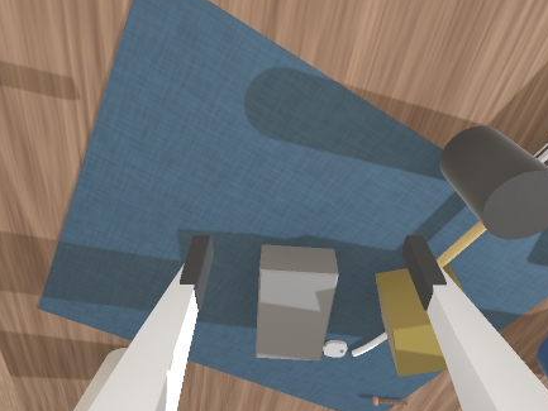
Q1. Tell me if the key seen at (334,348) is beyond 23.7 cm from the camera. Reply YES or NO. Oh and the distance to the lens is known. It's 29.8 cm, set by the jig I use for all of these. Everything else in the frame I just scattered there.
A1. YES

